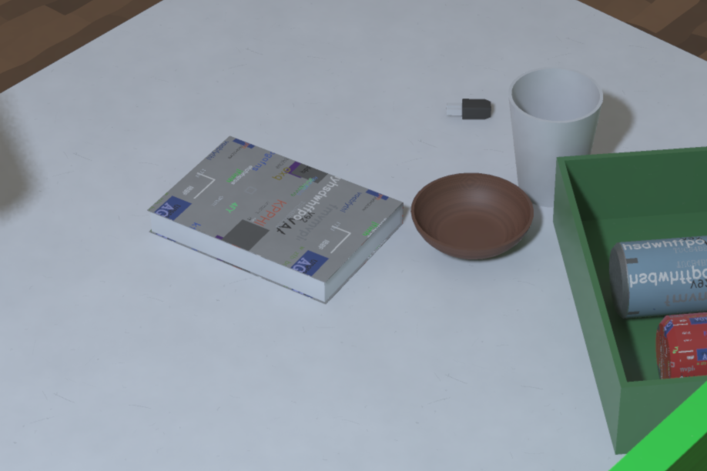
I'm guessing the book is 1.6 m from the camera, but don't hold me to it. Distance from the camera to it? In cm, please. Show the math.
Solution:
True span ≈ 19.4 cm
Edges: (181, 178), (371, 256)
Apparent span = sqrt((371 - 181)^2 + (256 - 178)^2) = 205 px
Focal length ≈ 2220 px
Depth = focal length * true span / apparent span = 2220 * 19.4 / 205 = 210.1 cm
